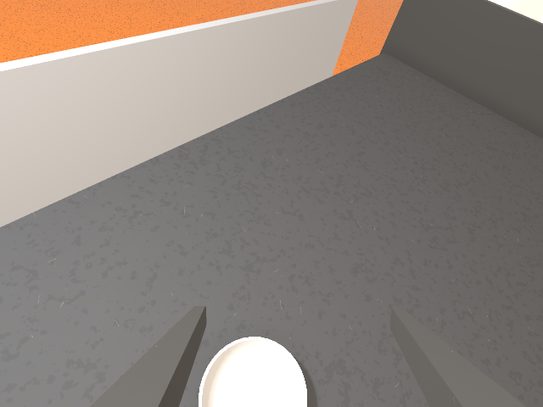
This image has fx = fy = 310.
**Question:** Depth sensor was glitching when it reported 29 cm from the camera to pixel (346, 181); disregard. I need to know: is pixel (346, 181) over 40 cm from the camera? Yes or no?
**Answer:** Yes

